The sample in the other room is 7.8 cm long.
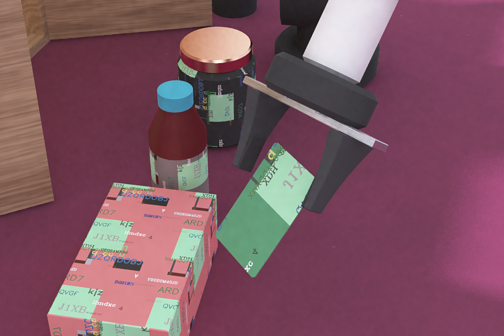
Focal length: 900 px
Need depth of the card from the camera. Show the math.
Real size ~ 8.6 cm
Opposite edges: (234, 257), (297, 161)
Size in the image = sqrt((297 - 234)**2 + (257 - 161)**2) = 115 px
Depth = focal length * real size / size in the image = 900 * 8.6 / 115 = 67.3 cm
